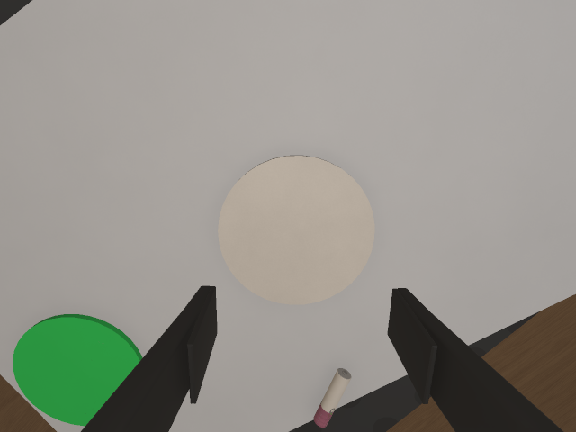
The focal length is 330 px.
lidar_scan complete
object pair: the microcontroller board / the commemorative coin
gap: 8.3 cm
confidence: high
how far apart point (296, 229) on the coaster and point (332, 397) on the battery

approx. 12.1 cm

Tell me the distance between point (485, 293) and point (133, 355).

approx. 23.9 cm

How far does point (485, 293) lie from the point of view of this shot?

approx. 21.9 cm

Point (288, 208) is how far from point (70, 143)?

approx. 13.2 cm

